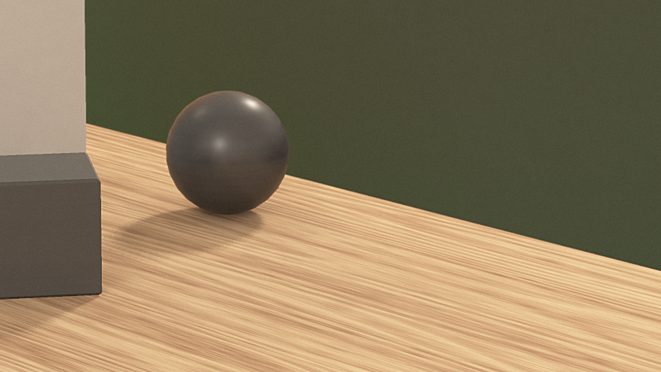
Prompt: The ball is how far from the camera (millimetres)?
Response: That's 1004 mm.

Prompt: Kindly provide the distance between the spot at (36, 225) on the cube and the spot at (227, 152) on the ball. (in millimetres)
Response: My estimate is 119 mm.

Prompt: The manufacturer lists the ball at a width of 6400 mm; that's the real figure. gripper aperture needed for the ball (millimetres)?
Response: I think there's been a mix-up: it looks like 49 mm, not 6400 mm.

